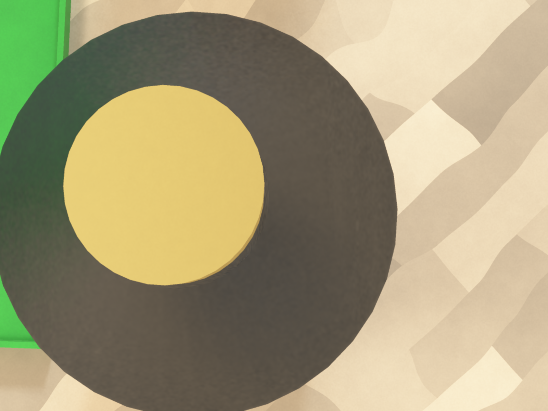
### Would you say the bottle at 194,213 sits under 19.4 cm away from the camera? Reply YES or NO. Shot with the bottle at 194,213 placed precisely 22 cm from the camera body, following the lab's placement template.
NO

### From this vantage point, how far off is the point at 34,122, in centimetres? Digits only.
30.3

